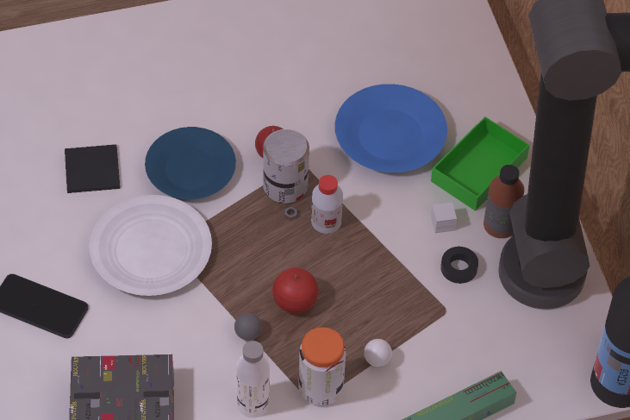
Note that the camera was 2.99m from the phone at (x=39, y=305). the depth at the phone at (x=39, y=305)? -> 2.99m
